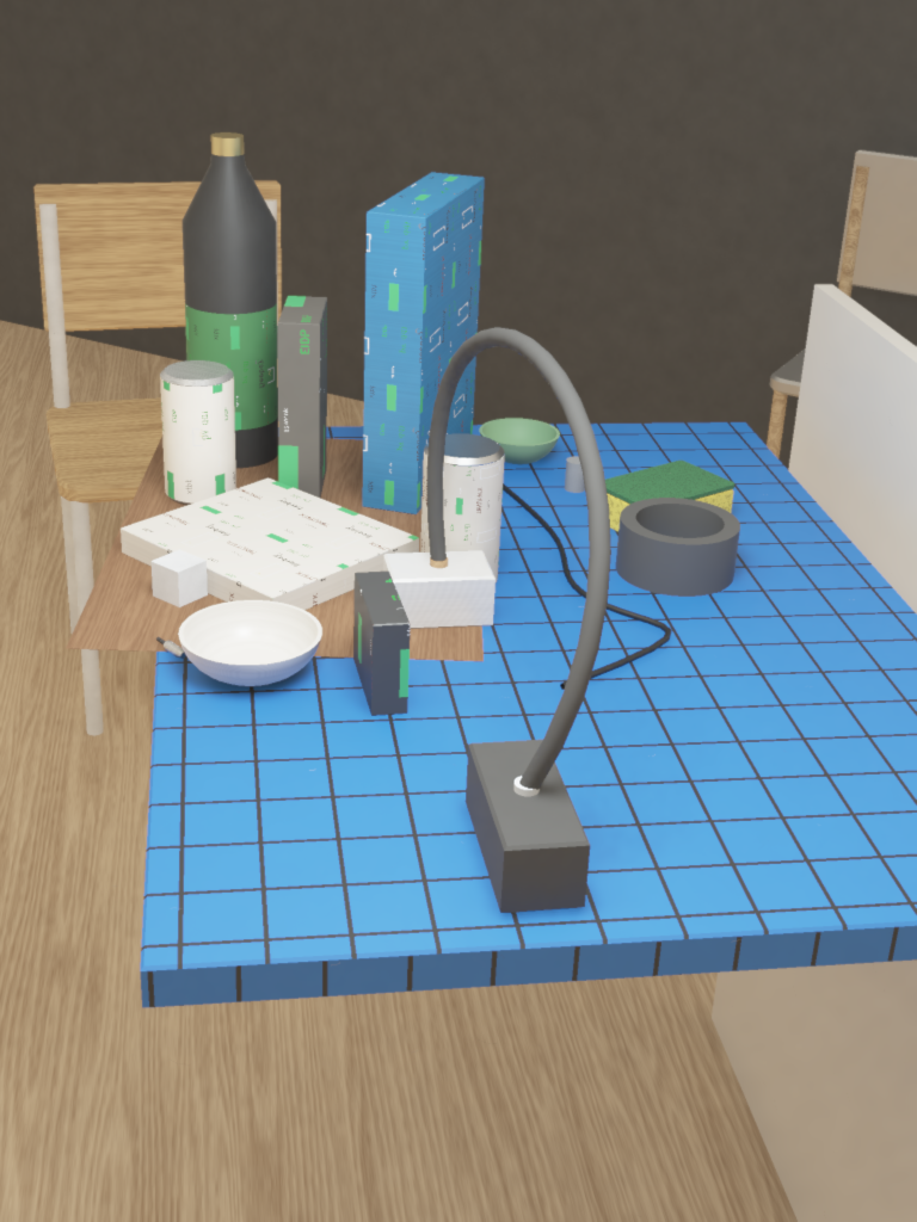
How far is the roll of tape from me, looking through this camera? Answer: 4.4 ft
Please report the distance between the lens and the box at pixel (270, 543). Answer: 4.4 ft
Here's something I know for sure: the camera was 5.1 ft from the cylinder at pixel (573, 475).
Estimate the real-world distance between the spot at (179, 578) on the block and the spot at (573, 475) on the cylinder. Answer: 1.4 ft
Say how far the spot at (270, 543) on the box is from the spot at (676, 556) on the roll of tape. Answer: 1.1 ft
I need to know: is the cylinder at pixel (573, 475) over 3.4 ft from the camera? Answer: yes
